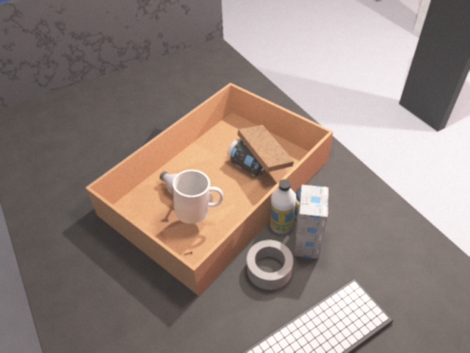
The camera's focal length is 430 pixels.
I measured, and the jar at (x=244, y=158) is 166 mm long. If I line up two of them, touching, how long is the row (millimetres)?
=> It works out to 332 mm.
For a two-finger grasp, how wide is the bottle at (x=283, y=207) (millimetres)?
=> For the bottle at (x=283, y=207), the width is 78 mm.
